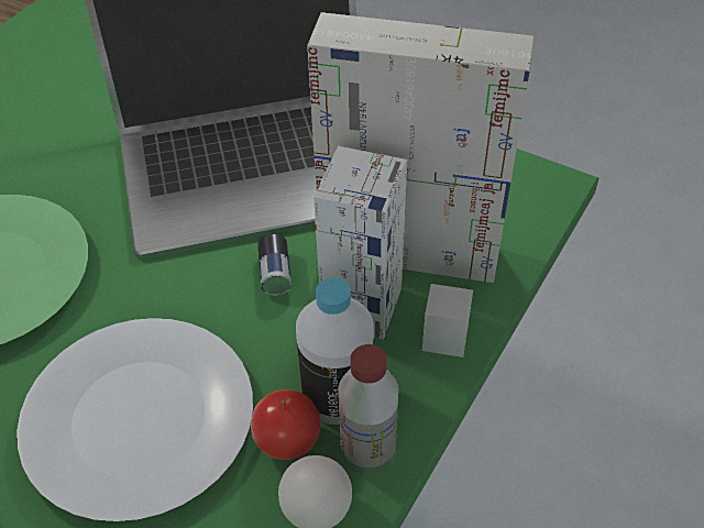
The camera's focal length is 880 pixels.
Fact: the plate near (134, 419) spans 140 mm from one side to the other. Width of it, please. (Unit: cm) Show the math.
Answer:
Real size ≈ 14.0 cm, as given
No estimate is needed, so the answer is 14.0 cm.
